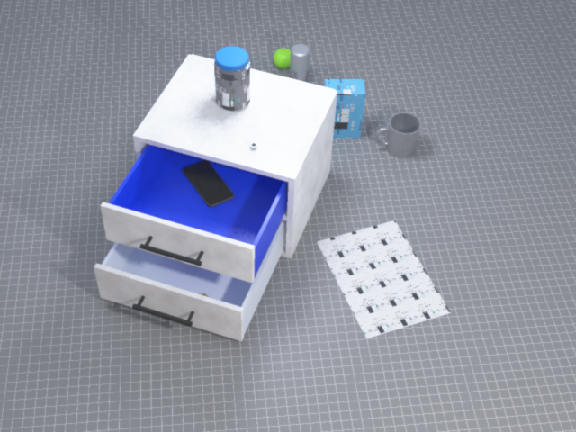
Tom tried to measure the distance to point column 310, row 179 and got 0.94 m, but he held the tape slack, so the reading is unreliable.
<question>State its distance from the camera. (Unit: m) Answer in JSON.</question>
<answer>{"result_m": 2.07}</answer>
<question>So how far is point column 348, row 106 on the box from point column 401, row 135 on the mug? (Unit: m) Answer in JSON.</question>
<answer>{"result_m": 0.16}</answer>
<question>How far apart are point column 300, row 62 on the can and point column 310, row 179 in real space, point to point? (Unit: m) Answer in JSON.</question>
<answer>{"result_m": 0.48}</answer>
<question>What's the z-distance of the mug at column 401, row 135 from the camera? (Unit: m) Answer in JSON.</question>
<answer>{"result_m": 2.27}</answer>
